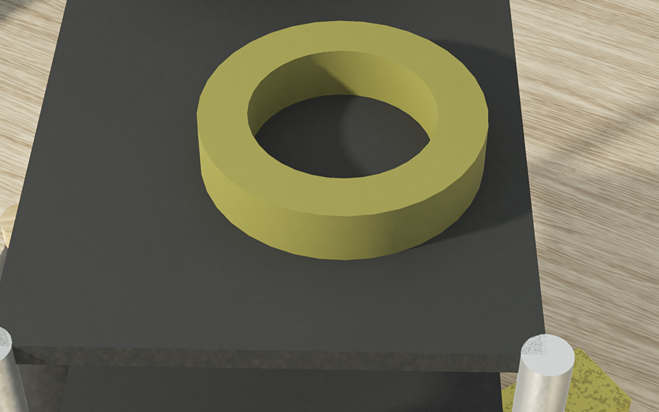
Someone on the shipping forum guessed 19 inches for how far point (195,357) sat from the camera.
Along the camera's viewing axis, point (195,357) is 21 inches out.
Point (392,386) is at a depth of 26.9 inches.
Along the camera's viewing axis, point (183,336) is 21 inches out.
